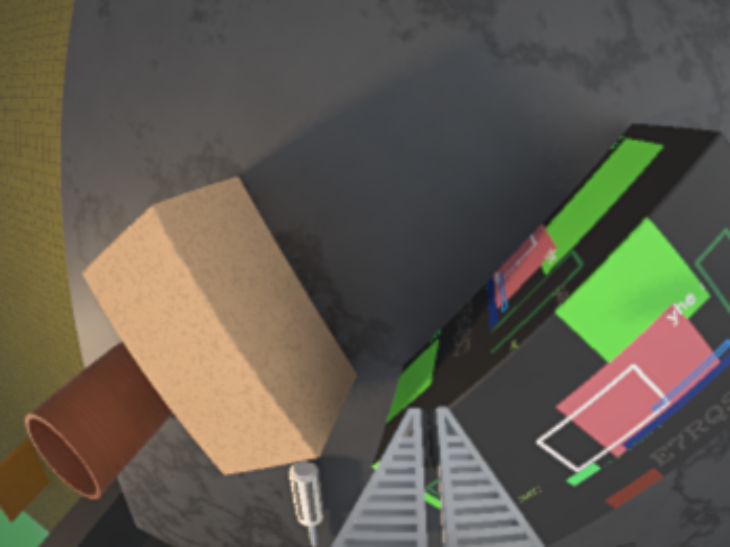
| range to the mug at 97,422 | 9.2 inches |
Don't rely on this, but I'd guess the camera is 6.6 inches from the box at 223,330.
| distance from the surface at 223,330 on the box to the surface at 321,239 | 3.1 inches |
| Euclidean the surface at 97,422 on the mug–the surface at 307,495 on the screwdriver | 6.4 inches |
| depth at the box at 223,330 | 6.8 inches |
